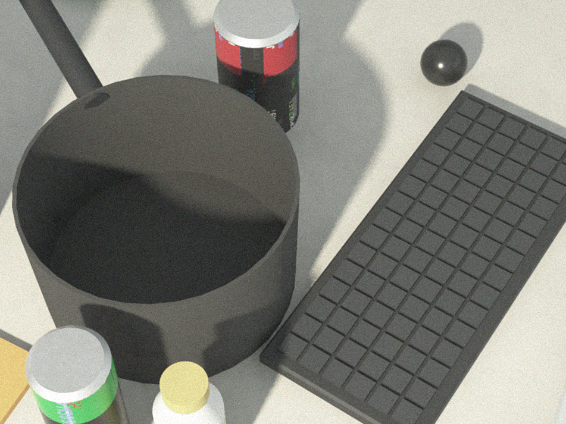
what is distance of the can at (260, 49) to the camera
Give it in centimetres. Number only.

89

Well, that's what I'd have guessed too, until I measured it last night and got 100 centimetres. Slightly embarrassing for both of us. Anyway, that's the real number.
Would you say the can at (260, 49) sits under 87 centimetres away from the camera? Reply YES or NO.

NO.

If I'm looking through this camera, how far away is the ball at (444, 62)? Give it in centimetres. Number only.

111

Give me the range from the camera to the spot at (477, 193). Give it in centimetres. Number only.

105

